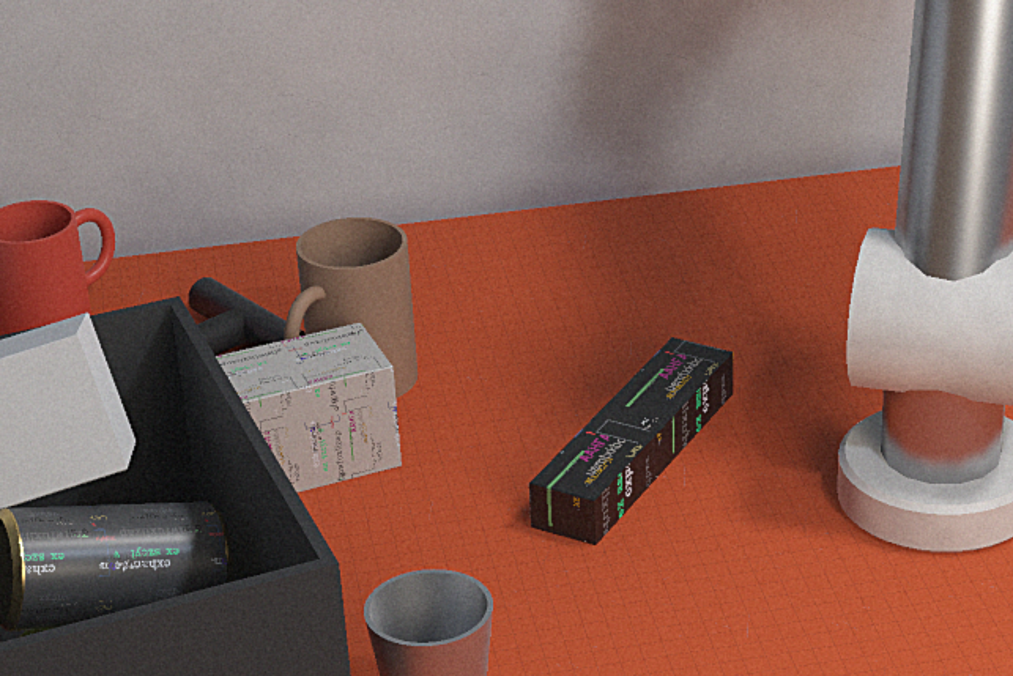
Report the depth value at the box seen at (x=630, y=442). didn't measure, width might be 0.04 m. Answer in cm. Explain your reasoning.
Actual size ≈ 5.5 cm
Edge pixels: (601, 411), (664, 468)
Size in pixels = √((664 − 601)² + (468 − 411)²) = 85 px
Focal length ≈ 2490 px
Depth = focal length × actual size / size in pixels = 2490 × 5.5 / 85 = 161.1 cm
